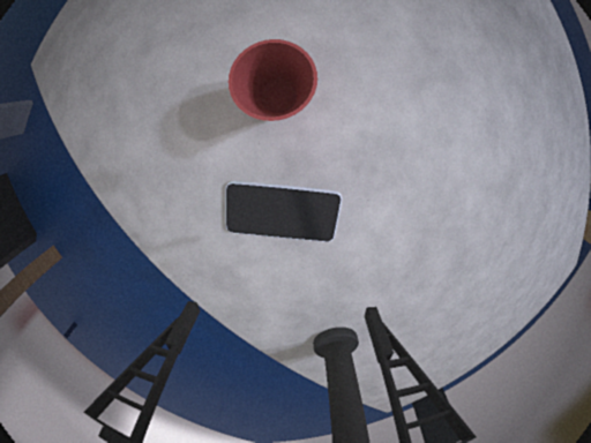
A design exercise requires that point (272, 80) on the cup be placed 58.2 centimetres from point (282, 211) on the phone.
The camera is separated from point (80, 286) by 131.9 centimetres.
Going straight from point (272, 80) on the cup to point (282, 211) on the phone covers 16 centimetres.
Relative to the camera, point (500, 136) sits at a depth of 23.7 centimetres.
